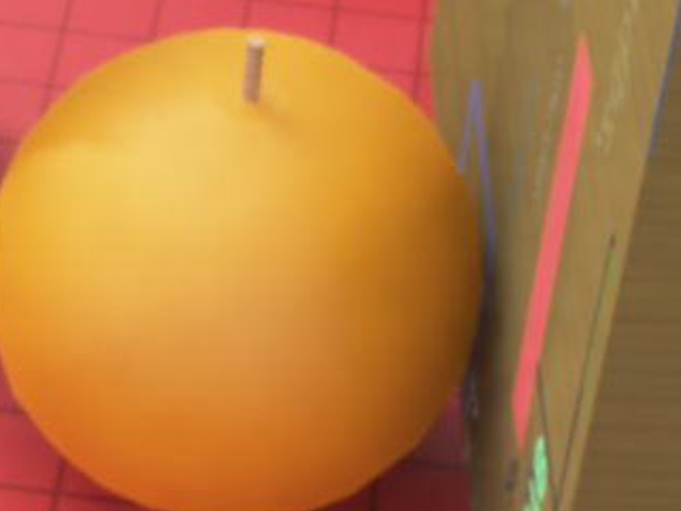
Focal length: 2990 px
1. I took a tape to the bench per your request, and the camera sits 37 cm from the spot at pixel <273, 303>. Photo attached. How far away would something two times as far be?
74 cm
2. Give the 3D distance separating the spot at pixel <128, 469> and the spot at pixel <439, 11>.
approx. 12.1 cm
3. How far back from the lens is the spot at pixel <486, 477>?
approx. 40.2 cm
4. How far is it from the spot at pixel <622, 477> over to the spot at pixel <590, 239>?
approx. 2.7 cm
